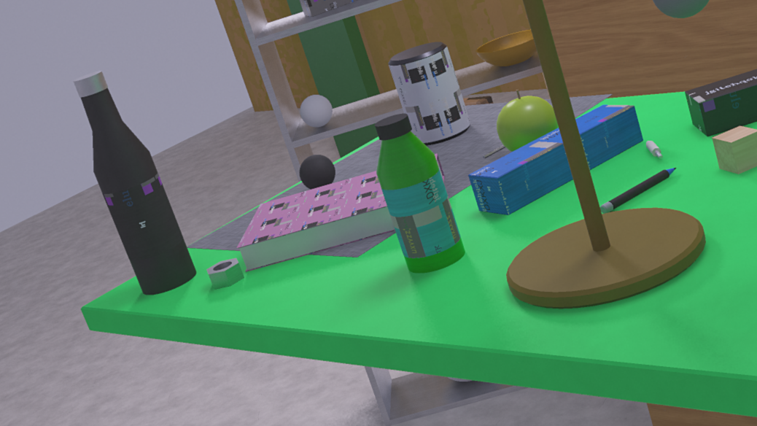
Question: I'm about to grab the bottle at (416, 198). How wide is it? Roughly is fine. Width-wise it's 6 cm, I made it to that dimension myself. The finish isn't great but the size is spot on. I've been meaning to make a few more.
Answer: The answer is 6 cm.

